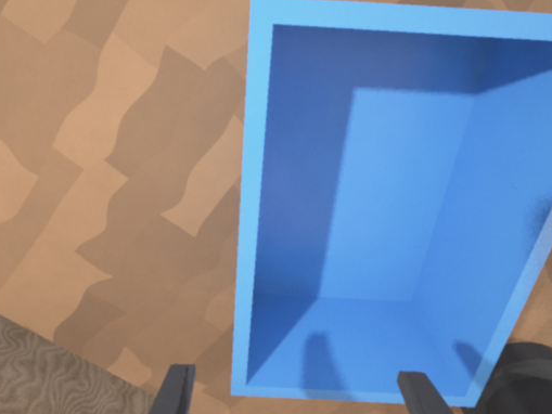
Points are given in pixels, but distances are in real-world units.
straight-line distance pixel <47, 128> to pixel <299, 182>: 6.2 inches
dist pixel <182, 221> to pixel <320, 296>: 4.5 inches
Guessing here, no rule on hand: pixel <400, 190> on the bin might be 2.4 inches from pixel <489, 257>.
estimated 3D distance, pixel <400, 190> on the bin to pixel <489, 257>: 2.5 inches
